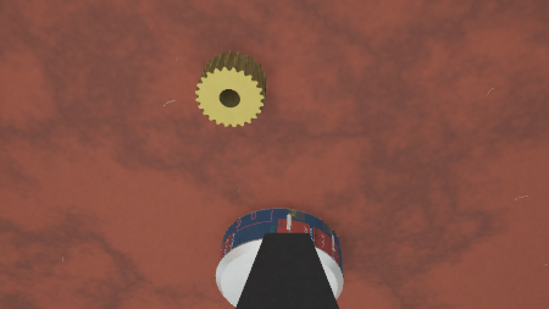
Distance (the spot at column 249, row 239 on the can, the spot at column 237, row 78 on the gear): 10.7 centimetres.
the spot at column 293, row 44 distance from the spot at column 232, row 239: 13.3 centimetres.
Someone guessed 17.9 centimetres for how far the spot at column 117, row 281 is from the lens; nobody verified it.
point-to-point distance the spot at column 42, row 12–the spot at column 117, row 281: 21.8 centimetres.
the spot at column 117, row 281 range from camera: 36.2 centimetres.
